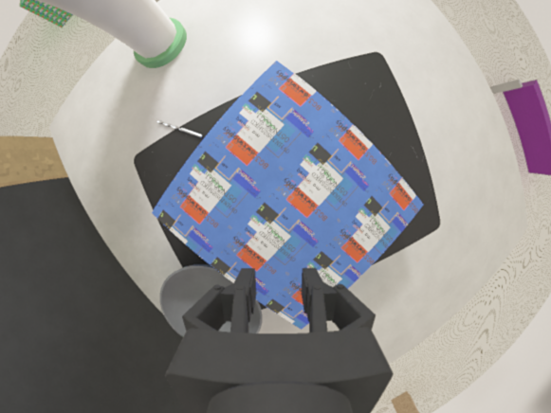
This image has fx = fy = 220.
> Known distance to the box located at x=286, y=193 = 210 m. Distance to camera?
About 209 millimetres, going by the photo. Is 210 m a typo?
